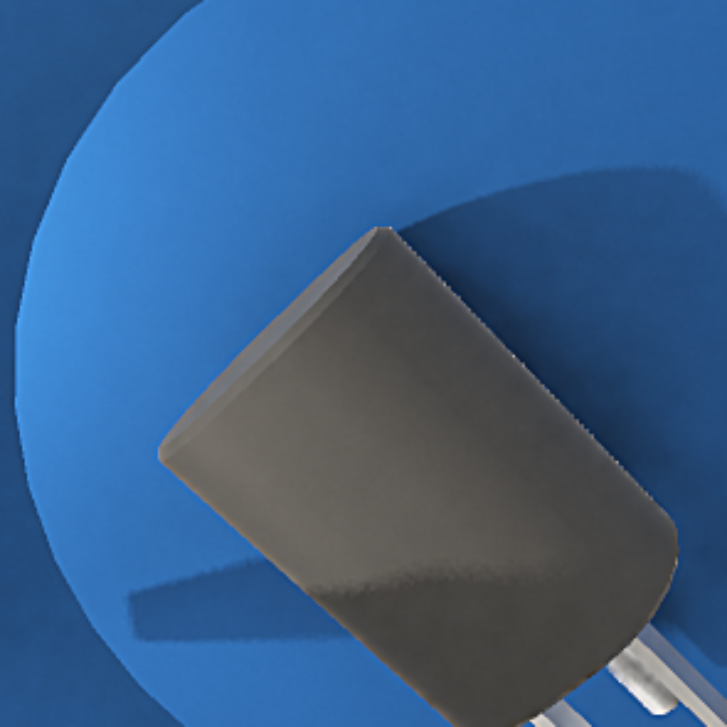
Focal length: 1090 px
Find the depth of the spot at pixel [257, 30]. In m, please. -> about 0.111 metres
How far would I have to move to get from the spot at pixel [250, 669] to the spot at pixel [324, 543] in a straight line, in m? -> about 0.043 metres
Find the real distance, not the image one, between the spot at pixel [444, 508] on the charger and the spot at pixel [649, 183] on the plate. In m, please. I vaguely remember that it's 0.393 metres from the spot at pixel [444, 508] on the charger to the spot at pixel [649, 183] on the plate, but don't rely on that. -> about 0.041 metres
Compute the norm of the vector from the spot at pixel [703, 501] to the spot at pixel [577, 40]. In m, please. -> about 0.052 metres
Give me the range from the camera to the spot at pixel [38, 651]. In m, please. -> about 0.133 metres
